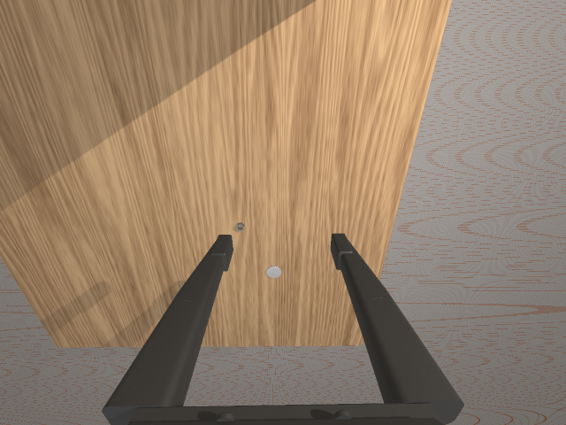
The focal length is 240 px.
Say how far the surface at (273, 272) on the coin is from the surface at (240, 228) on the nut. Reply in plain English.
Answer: roughly 8.7 centimetres
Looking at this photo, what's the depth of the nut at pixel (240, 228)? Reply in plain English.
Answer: 32.3 centimetres from the camera.
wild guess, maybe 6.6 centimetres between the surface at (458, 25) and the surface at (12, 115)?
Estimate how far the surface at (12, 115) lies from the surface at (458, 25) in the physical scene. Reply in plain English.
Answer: I'd say 136.5 centimetres.
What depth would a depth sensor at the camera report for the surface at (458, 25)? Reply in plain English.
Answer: Its depth is about 96.2 centimetres.
